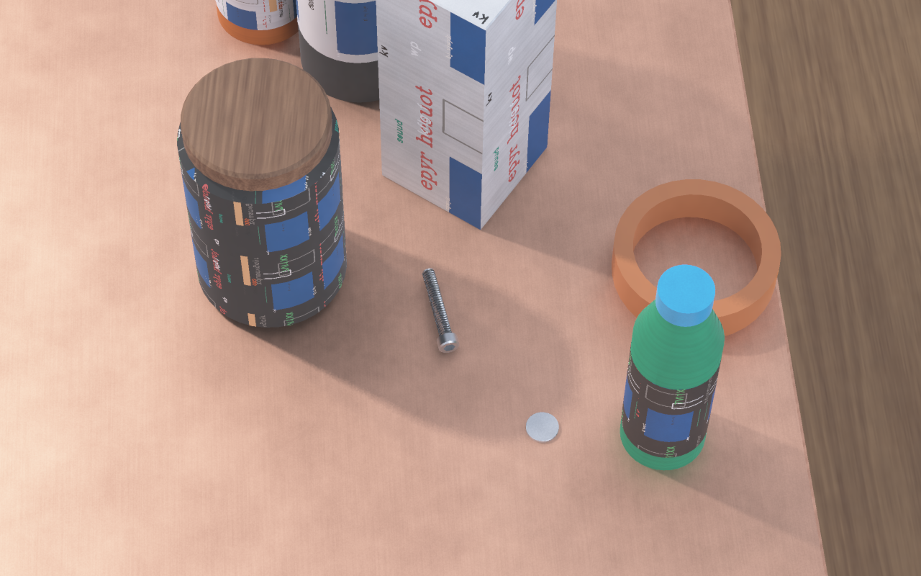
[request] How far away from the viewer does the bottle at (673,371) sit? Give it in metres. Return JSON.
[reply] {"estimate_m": 1.2}
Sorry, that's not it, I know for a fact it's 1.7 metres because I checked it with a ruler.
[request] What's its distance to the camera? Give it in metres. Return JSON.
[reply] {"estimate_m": 1.7}
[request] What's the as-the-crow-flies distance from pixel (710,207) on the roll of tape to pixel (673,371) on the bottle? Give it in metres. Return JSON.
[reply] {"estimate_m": 0.3}
